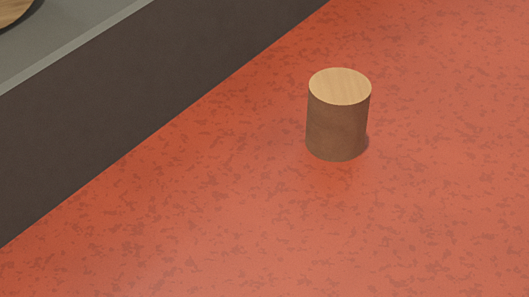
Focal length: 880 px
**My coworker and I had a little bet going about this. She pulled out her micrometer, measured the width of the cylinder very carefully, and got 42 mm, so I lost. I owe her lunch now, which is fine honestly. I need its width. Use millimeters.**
42

